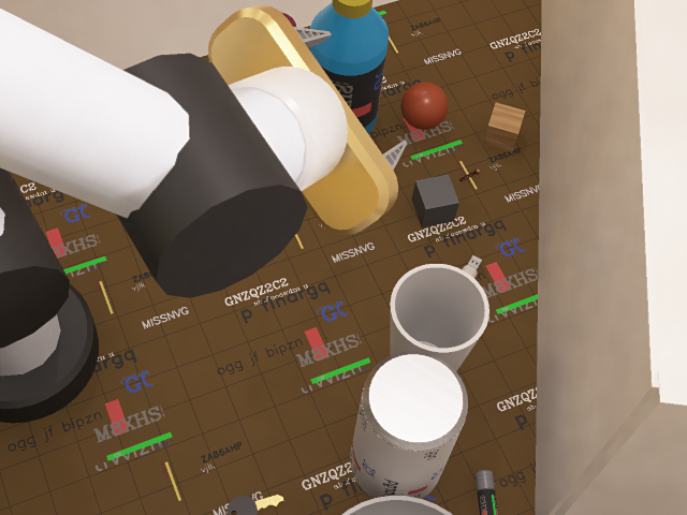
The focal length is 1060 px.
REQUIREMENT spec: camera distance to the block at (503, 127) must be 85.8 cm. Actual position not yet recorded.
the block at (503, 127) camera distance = 88 cm
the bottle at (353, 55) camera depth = 80.1 cm
